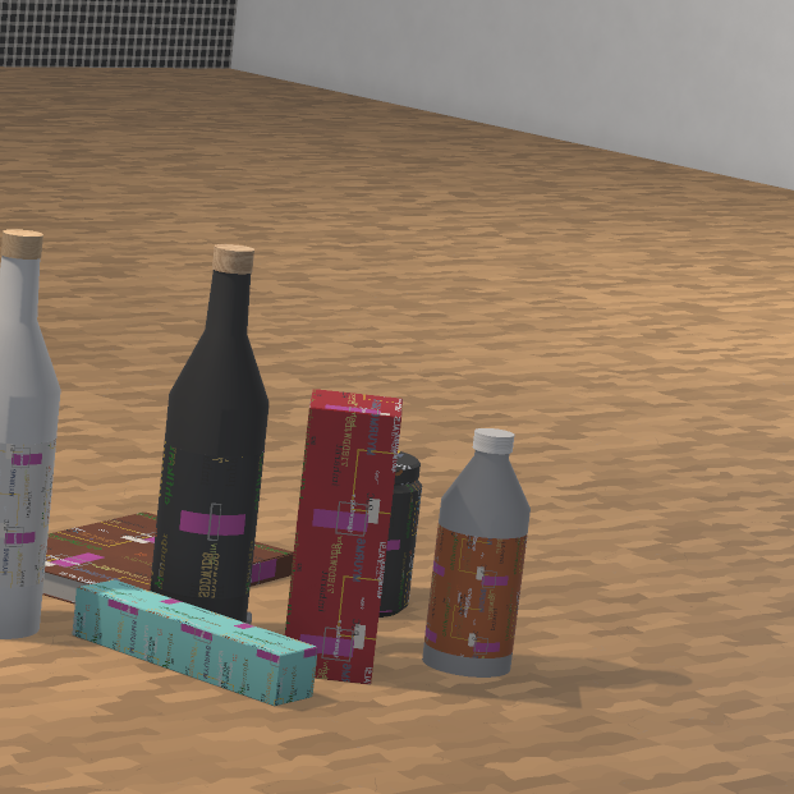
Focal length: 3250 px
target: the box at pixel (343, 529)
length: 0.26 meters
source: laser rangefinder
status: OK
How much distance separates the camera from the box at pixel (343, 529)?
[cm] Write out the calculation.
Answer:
Physical size = 26.0 cm (from the question)
Edges: (325, 679), (357, 393)
Size in pixels = √((357 − 325)² + (679 − 393)²) = 288 px
Depth = focal length × physical size ÷ size in pixels = 3250 × 26.0 ÷ 288 = 293.4 cm
